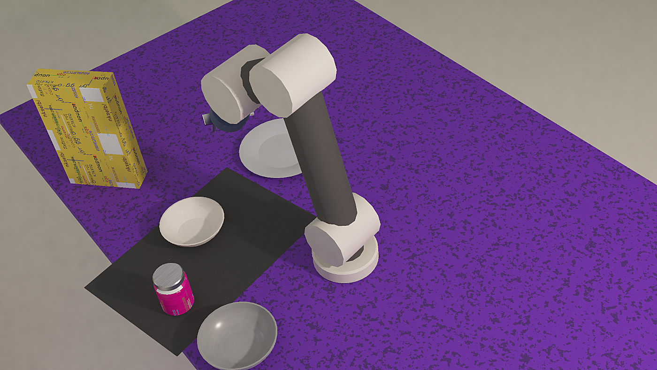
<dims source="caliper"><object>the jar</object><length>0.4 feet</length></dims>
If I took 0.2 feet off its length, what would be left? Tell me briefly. Going by the figure you gave, it's 0.2 feet.
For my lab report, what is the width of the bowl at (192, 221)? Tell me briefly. 0.5 feet
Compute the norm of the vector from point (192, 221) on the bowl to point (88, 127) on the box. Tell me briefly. It comes to 1.1 feet.
